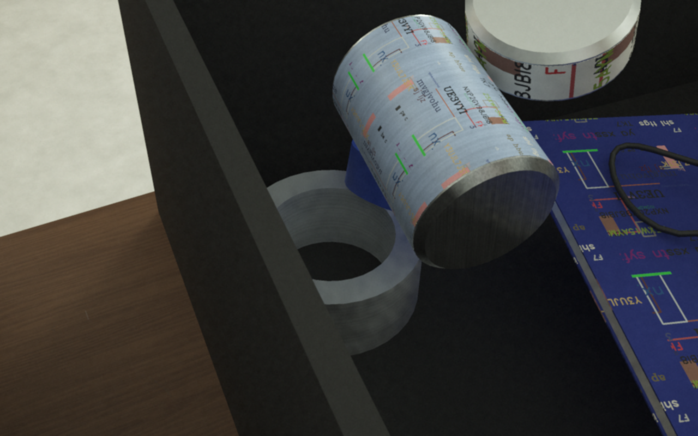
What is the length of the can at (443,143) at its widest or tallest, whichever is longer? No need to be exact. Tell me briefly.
around 13 cm
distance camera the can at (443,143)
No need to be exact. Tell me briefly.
Maybe 38 cm.
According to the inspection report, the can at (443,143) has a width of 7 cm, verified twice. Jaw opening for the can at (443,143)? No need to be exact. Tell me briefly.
7 cm wide.
